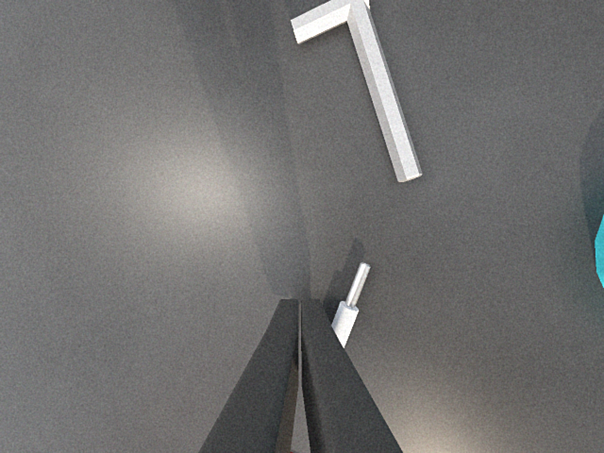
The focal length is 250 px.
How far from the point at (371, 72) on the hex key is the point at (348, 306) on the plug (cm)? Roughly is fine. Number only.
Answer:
9
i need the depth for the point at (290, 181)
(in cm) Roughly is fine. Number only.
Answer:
10
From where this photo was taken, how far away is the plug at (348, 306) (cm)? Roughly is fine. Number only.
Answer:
9
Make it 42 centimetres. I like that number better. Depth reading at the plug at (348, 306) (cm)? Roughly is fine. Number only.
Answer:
9
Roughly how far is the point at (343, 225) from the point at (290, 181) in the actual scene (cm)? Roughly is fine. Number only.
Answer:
3
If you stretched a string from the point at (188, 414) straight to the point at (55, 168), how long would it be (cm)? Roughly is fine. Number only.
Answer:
14
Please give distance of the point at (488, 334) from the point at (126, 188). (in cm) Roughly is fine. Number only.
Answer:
17
